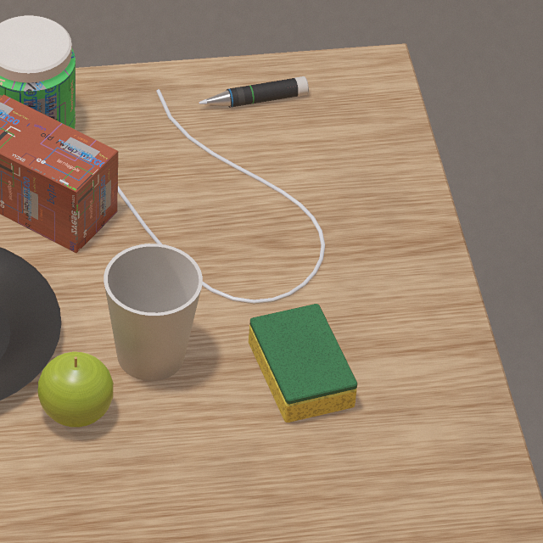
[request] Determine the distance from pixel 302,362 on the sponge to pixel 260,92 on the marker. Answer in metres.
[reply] Approx. 0.34 m.
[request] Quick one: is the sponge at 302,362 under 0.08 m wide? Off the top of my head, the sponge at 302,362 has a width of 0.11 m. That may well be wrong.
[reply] Yep.
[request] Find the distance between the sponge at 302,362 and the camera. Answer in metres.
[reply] Approx. 2.11 m.
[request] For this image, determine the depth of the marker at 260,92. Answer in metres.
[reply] Approx. 2.36 m.
